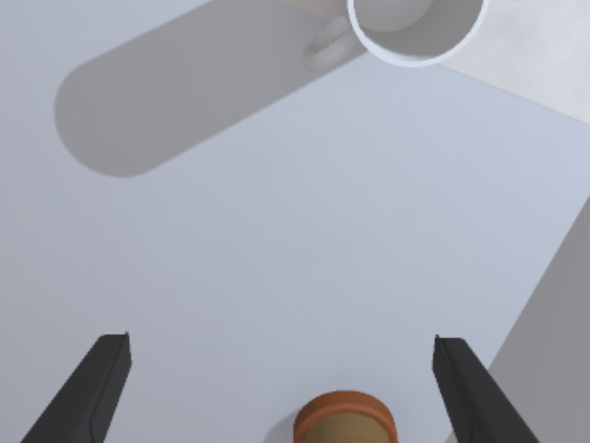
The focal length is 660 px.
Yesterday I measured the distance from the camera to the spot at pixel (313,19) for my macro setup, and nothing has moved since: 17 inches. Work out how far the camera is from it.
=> 17 inches
